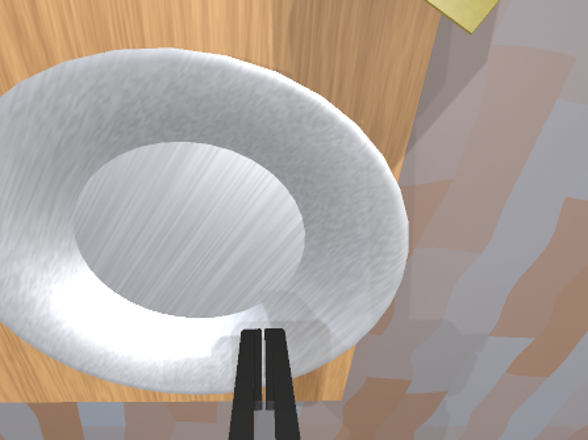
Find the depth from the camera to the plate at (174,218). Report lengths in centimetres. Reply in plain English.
Maybe 15.2 centimetres.

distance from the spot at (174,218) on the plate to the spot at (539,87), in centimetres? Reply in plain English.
Somewhere around 12 centimetres.

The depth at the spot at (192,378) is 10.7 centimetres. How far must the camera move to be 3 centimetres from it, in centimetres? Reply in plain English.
That would be 7.7 centimetres.

